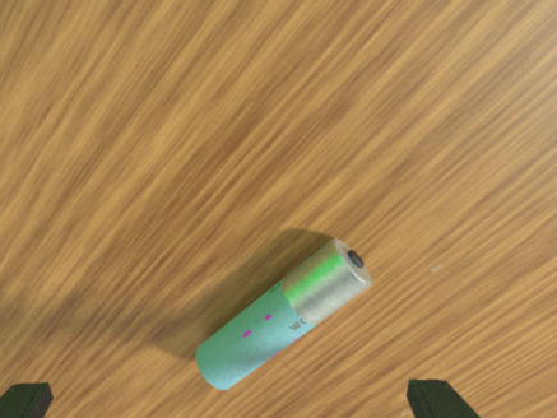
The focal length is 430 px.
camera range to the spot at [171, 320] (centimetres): 12.1
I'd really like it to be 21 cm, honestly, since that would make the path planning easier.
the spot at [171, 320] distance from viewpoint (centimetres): 12.1
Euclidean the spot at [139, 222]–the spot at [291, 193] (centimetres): 3.9
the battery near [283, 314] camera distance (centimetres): 10.4
